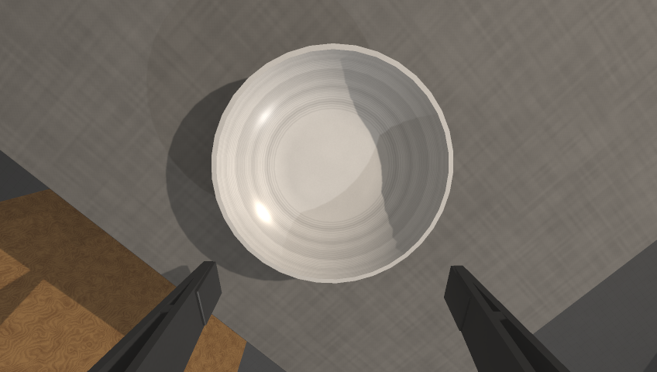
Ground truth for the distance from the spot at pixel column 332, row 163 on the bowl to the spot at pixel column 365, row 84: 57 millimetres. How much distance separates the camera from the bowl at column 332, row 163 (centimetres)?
About 20.2 cm
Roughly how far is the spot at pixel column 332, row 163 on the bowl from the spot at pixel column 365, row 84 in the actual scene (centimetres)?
5.7 cm
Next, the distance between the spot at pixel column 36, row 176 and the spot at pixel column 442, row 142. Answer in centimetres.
About 28 cm
